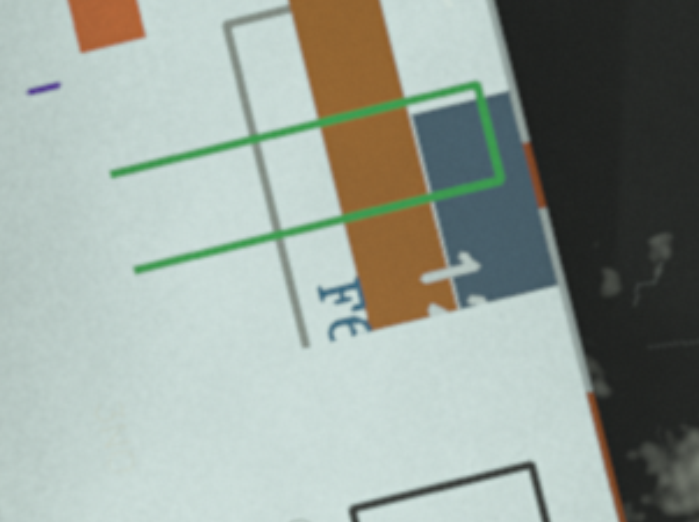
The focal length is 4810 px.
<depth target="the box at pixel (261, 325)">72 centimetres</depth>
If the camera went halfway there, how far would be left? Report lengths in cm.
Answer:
36 centimetres
